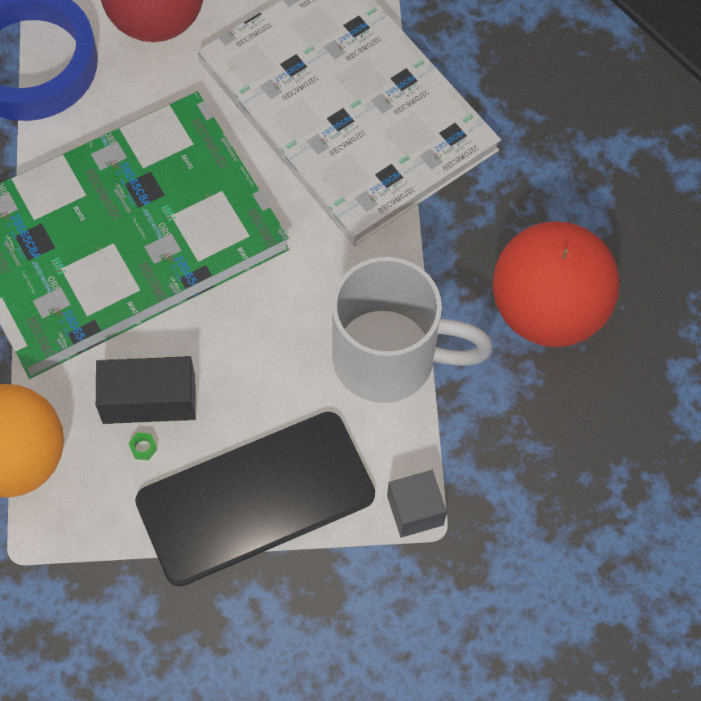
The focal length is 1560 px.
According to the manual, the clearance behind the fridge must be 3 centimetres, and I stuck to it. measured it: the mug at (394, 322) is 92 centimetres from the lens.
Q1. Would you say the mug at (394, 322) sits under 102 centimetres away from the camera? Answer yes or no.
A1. yes

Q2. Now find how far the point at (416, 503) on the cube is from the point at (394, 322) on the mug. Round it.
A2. ~12 centimetres

